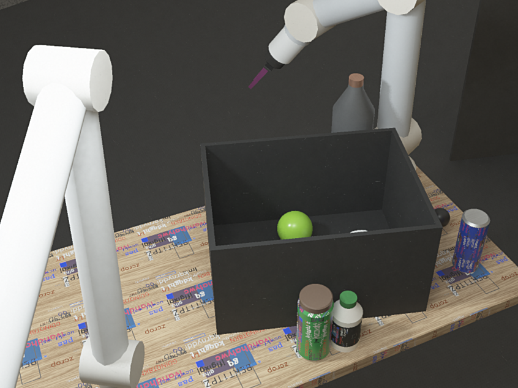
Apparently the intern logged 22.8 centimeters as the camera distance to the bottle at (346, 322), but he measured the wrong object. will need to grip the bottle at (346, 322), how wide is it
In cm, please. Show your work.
Depth ≈ 122.7 cm
Endpoints: (332, 320), (361, 322)
Size in the image = √((361 − 332)² + (322 − 320)²) = 29 px
Focal length ≈ 700 px
Real size = depth × size in the image ÷ focal length = 122.7 × 29 ÷ 700 = 5.1 cm
